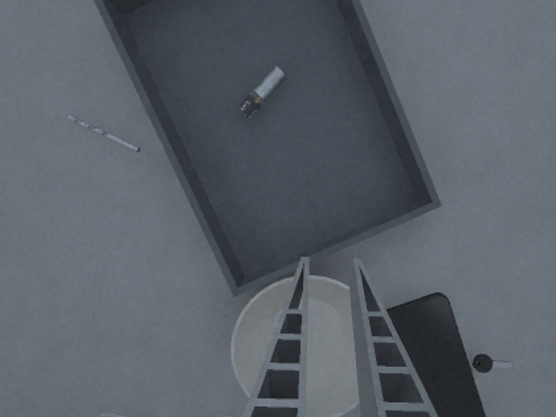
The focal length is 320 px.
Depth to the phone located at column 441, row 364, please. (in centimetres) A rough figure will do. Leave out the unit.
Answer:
29
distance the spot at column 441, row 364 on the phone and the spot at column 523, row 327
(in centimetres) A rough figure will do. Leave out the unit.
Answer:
9
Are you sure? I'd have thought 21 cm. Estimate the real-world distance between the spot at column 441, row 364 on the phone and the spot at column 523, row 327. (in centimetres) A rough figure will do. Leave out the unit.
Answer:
9
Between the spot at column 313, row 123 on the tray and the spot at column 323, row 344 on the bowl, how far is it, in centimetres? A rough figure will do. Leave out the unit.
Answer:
21
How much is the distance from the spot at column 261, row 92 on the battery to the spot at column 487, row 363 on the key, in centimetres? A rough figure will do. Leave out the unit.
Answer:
34
